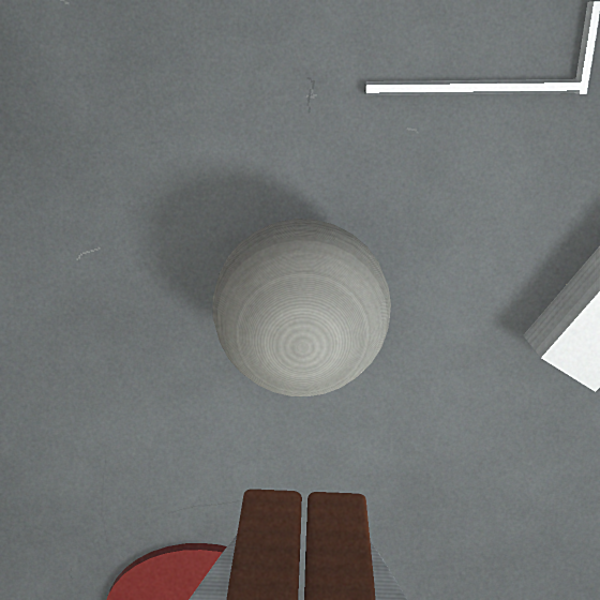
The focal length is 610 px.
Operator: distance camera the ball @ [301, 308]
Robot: About 17 cm.
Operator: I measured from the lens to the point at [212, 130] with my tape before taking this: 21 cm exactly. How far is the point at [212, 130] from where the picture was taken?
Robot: That's 21 cm.
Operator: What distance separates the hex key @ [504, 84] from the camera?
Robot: 20 cm from the camera.
